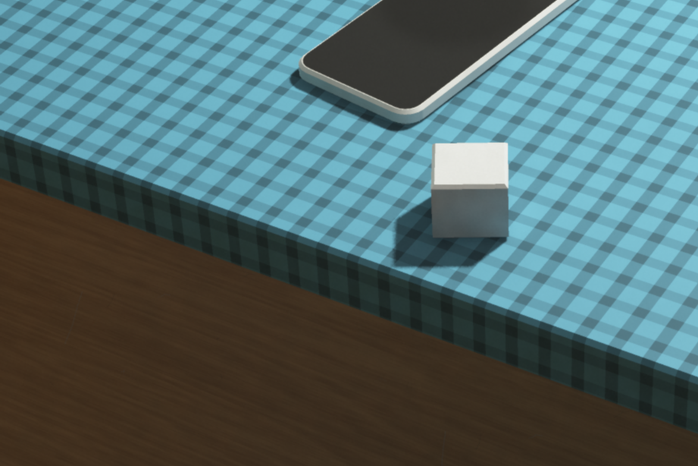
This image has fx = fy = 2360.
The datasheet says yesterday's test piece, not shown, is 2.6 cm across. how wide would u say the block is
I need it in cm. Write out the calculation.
Depth ≈ 97.5 cm
Endpoints: (431, 190), (508, 190)
Size in pixels = 508 - 431 = 77 px
Physical size = depth × size in pixels / focal length = 97.5 × 77 / 2360 = 3.2 cm
